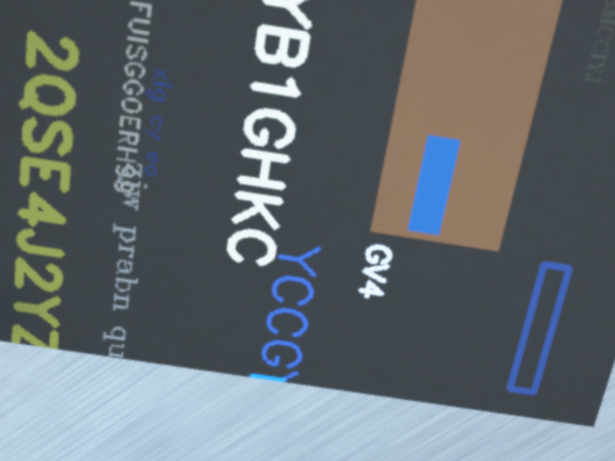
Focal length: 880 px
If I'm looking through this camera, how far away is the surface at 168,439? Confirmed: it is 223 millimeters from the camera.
223 millimeters
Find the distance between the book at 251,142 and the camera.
186 millimeters
